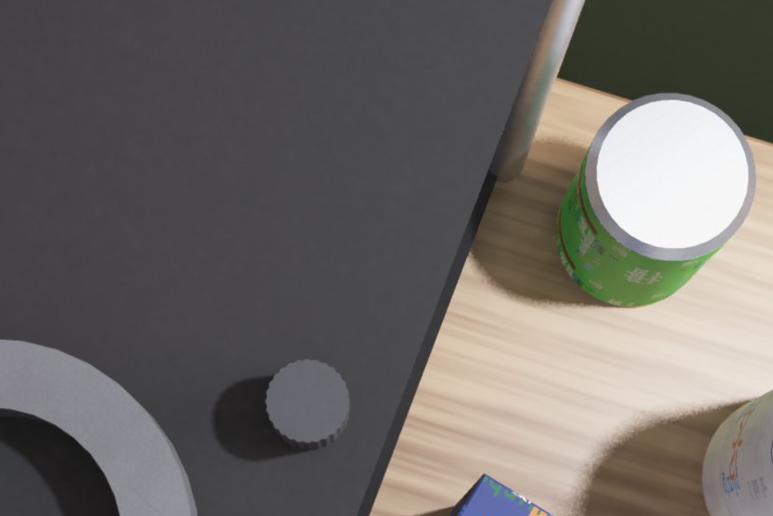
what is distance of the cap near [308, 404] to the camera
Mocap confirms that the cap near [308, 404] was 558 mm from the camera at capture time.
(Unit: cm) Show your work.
Distance from the camera ~ 55.8 cm (given)
Answer: 55.8 cm
